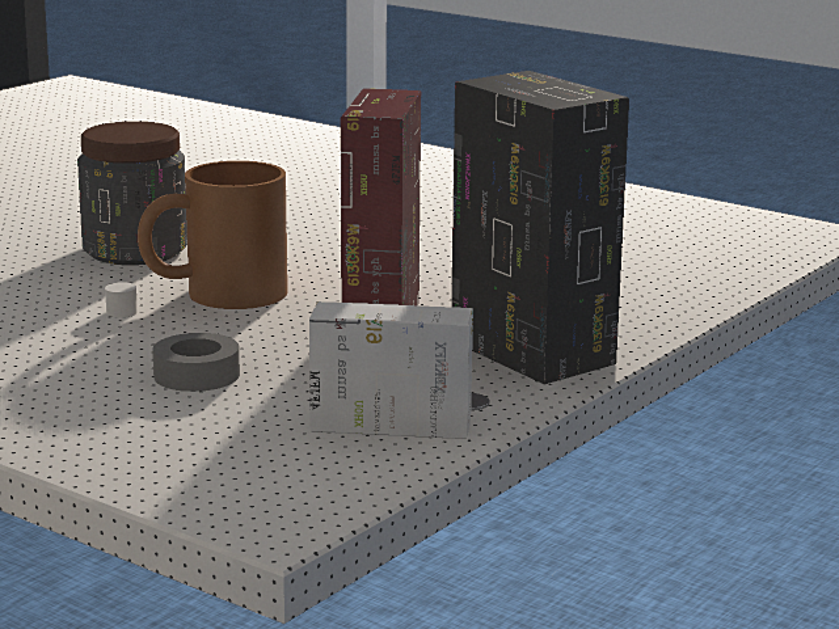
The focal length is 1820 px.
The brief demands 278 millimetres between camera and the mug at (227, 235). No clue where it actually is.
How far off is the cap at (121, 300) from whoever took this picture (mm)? Measured from the camera, the cap at (121, 300) is 1251 mm away.
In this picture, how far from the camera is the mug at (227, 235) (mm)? In camera coordinates, the mug at (227, 235) has a depth of 1256 mm.
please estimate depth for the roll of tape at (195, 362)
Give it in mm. The z-distance from the camera to the roll of tape at (195, 362) is 1125 mm.
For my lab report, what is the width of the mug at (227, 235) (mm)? The width of the mug at (227, 235) is 103 mm.
